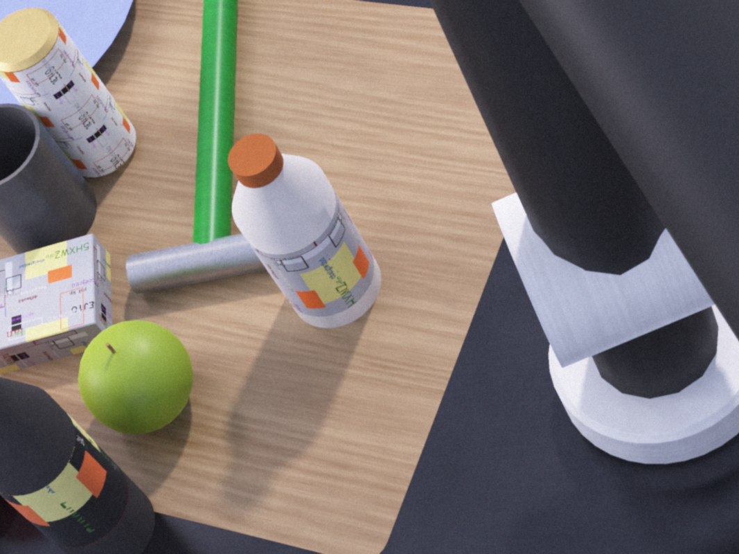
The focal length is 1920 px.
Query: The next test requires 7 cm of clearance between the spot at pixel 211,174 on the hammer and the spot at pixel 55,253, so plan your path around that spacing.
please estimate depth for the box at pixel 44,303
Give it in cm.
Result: 128 cm
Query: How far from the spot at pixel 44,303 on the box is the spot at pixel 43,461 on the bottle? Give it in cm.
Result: 22 cm
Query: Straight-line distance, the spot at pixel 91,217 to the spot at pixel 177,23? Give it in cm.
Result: 17 cm
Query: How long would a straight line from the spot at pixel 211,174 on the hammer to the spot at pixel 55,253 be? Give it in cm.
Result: 12 cm
